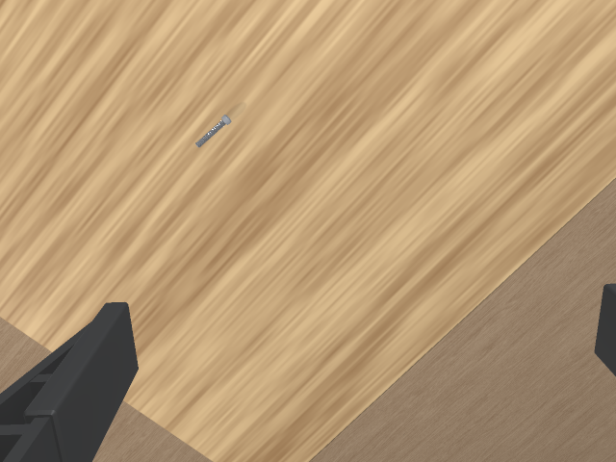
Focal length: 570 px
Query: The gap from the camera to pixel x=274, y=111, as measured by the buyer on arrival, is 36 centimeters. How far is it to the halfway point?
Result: 18 centimeters.
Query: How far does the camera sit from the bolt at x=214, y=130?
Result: About 35.8 centimeters.
